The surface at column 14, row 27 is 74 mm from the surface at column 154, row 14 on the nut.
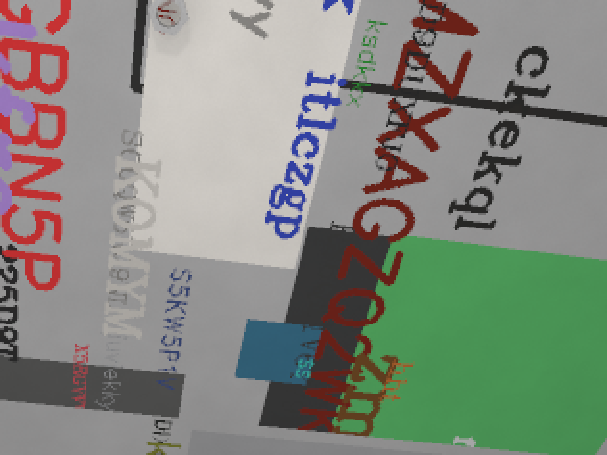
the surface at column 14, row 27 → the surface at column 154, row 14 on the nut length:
74 mm
